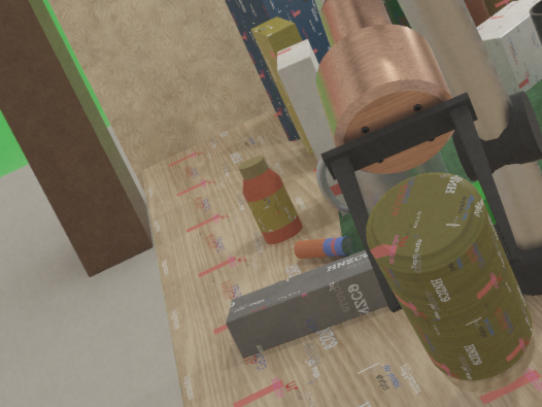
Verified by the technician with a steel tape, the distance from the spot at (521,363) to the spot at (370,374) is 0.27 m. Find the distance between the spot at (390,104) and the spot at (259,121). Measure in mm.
1021 mm
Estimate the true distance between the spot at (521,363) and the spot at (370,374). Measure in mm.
Based on your figure, 270 mm.
